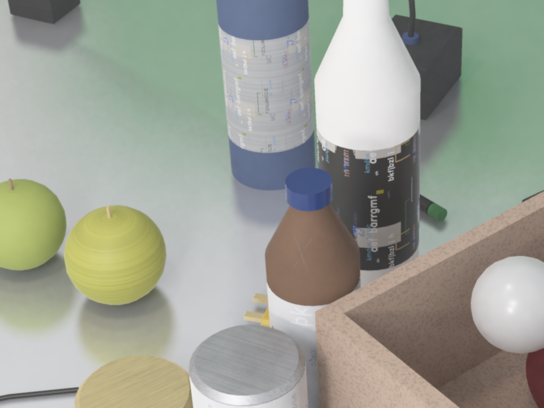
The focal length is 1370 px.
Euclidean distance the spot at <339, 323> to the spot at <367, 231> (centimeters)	16
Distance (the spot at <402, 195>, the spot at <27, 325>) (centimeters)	31
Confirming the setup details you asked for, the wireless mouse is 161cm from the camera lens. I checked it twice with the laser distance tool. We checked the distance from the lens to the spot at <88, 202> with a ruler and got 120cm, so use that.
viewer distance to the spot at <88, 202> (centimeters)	120
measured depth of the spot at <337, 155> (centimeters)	99
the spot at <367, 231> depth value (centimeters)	102
